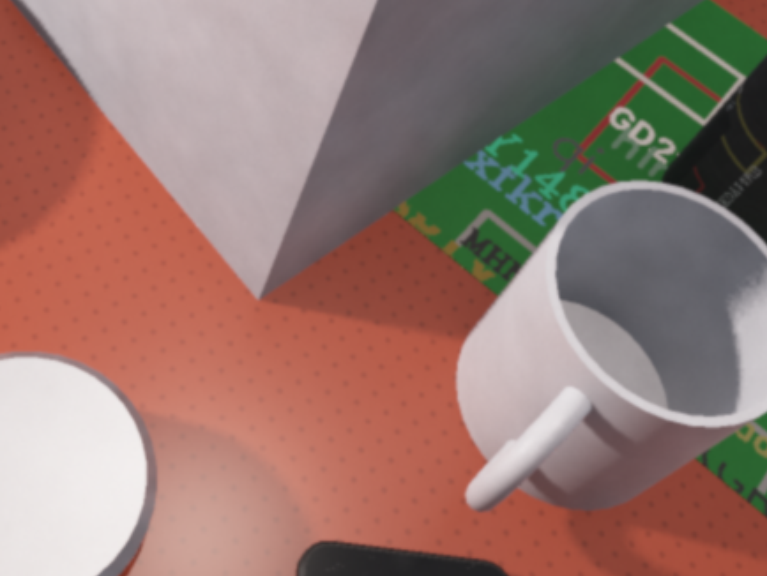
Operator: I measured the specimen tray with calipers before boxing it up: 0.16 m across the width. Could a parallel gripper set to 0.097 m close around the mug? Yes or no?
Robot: Yes.
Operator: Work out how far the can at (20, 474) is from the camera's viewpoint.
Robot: Around 0.357 m.
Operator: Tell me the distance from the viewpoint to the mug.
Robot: Around 0.442 m.
